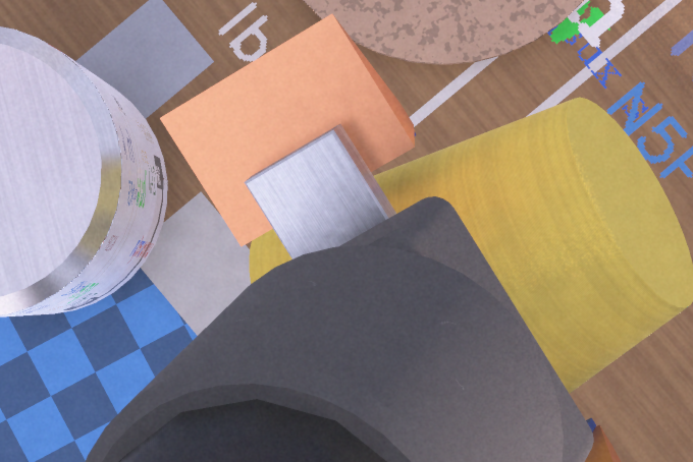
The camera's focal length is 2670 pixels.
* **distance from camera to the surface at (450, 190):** 0.573 meters.
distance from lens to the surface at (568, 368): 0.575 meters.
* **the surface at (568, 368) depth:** 0.575 meters.
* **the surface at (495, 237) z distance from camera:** 0.563 meters.
